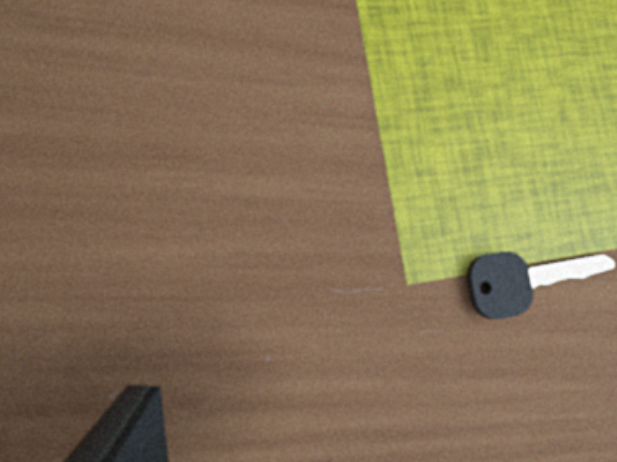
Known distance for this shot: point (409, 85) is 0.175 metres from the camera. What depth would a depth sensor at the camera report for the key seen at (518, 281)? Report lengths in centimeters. roughly 17 centimeters
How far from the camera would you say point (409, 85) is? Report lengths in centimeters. 17.5 centimeters
